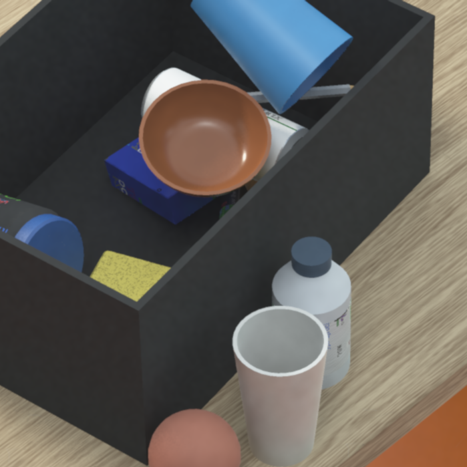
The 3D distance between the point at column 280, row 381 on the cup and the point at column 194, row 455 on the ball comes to 0.08 m.
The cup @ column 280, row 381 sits 2.49 m from the camera.
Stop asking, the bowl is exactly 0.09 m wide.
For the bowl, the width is 0.09 m.
